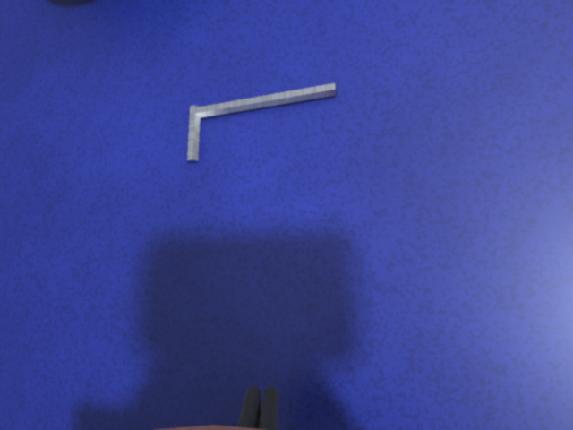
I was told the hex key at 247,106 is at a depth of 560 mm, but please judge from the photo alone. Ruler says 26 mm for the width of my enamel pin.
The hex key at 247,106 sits 162 mm from the camera.
